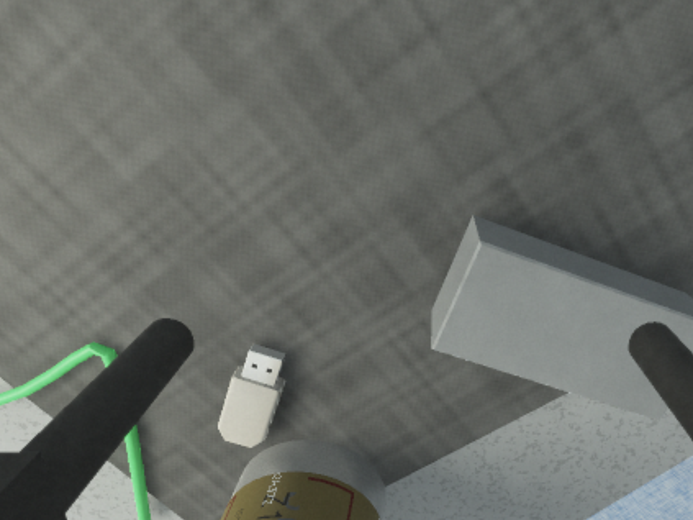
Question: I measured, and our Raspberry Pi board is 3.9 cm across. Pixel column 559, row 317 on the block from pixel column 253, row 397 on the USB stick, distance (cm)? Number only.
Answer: 11.1

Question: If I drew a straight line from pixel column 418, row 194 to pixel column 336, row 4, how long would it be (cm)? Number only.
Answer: 5.7

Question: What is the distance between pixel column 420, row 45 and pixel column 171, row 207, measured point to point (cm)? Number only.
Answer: 9.2

